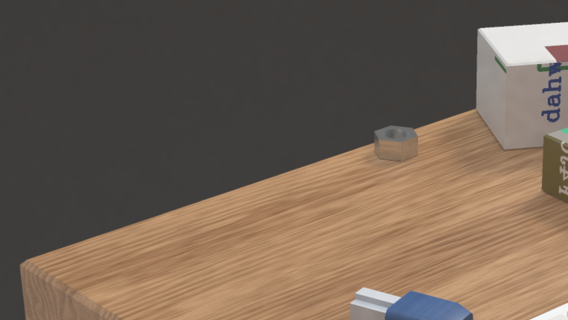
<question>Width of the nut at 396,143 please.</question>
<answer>1.7 cm</answer>
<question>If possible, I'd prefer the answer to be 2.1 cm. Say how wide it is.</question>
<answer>1.7 cm</answer>
